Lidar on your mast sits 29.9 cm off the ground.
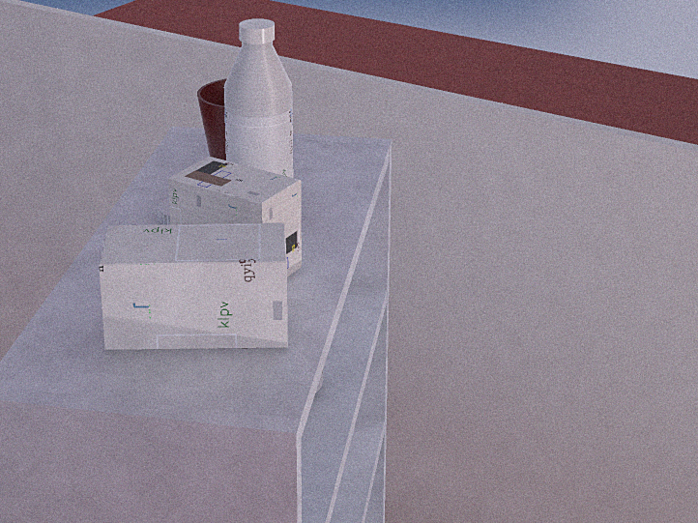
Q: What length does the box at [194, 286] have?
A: Roughly 13.6 cm.
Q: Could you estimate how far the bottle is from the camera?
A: 114.7 cm from the camera.
